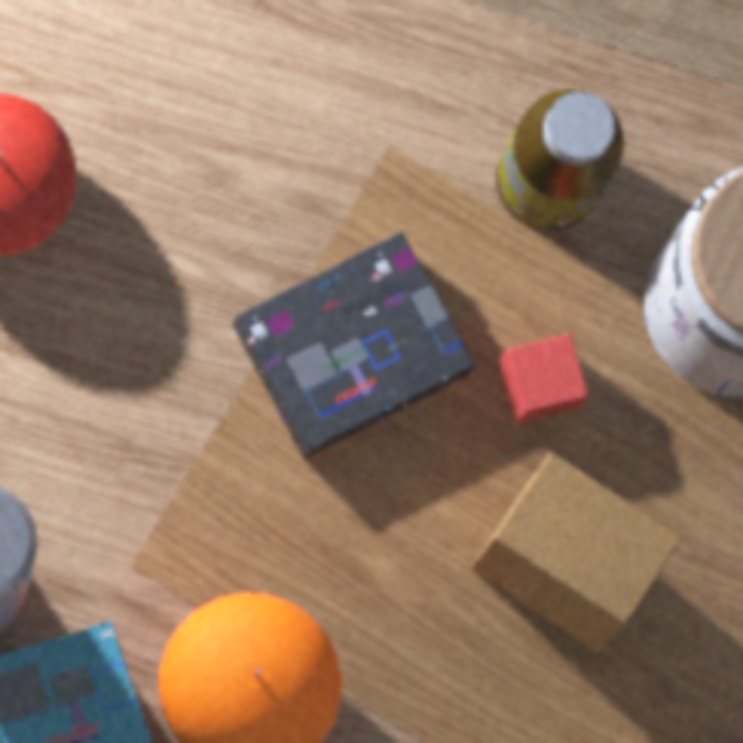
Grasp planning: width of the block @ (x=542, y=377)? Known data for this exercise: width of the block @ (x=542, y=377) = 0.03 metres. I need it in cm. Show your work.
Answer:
True size = 3.0 cm (given)
There's nothing to calculate: the width is 3.0 cm.
